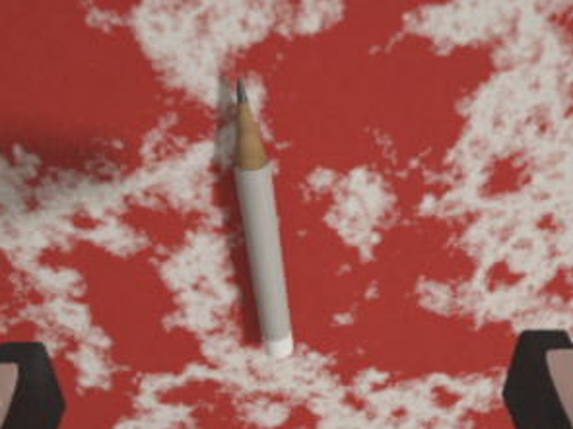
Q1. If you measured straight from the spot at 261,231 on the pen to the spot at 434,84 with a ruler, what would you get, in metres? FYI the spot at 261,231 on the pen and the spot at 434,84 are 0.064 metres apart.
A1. 0.064 metres

